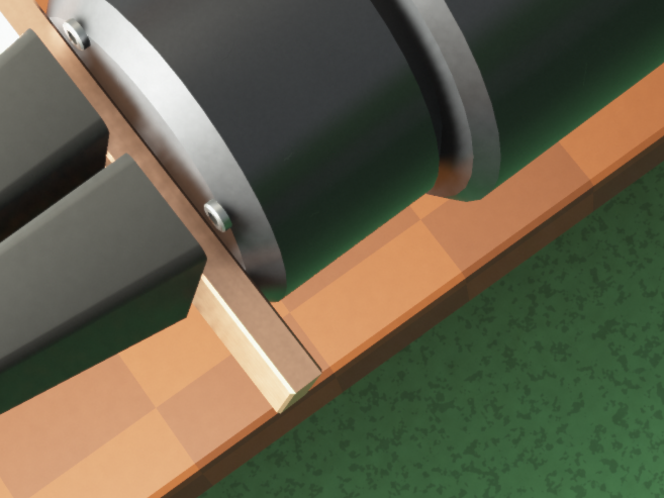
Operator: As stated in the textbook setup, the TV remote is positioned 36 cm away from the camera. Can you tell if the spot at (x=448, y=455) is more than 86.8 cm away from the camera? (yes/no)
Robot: yes
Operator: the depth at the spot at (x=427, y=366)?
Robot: 131.6 cm
